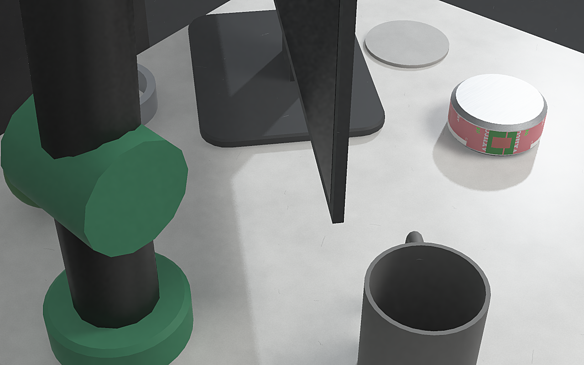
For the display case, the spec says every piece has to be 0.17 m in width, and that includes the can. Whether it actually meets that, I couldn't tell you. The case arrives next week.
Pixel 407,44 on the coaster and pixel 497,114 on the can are 0.175 m apart.
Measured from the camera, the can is 0.793 m away.
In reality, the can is 0.083 m wide.
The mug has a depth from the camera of 0.633 m.
